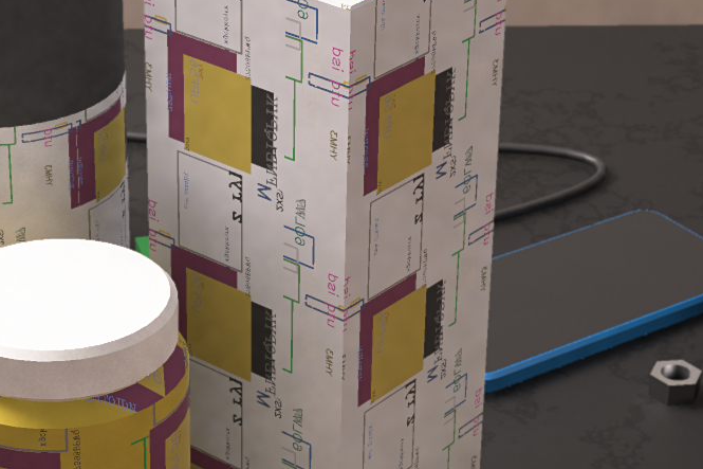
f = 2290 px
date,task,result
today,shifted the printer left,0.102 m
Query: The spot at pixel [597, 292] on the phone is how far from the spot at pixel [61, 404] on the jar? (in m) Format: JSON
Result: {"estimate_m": 0.319}
